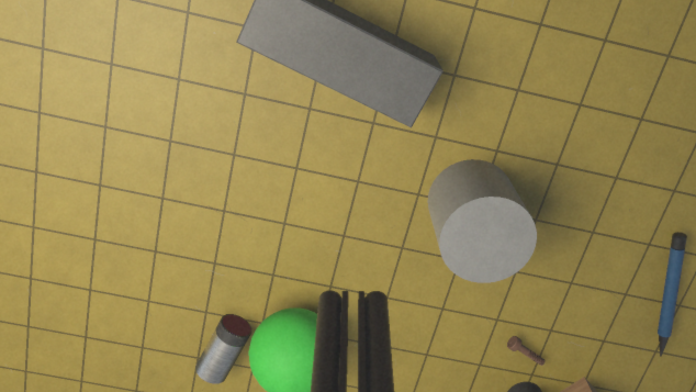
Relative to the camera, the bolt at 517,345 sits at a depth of 52 cm.
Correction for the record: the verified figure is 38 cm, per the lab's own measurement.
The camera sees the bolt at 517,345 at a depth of 38 cm.
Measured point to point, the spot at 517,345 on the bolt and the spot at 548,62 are 16 cm apart.
